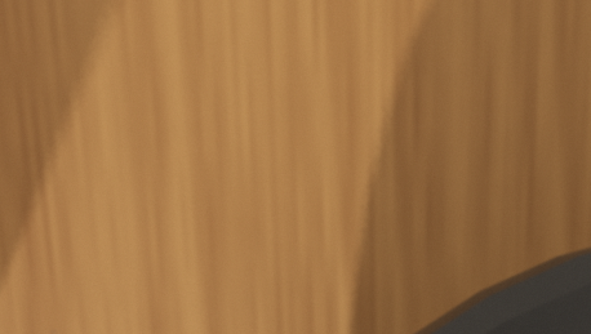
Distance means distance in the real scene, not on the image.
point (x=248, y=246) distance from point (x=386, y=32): 31 millimeters.
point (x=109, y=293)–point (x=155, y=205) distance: 13 millimeters.
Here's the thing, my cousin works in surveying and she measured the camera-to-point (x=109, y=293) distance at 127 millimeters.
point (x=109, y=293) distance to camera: 127 millimeters.
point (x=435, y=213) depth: 129 millimeters.
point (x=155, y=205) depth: 125 millimeters.
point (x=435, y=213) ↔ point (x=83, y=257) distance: 45 millimeters.
